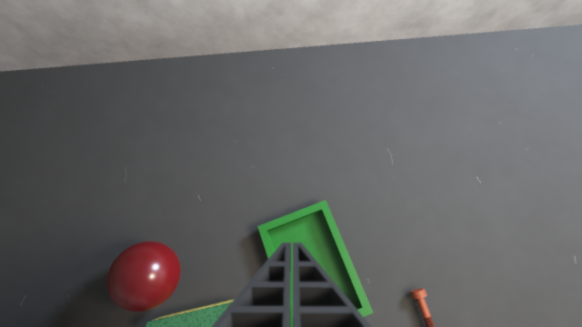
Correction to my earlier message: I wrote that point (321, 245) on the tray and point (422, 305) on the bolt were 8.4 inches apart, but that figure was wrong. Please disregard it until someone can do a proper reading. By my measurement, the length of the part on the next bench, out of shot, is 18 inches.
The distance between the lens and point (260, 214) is 13.2 inches.
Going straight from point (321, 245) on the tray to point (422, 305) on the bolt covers 4.6 inches.
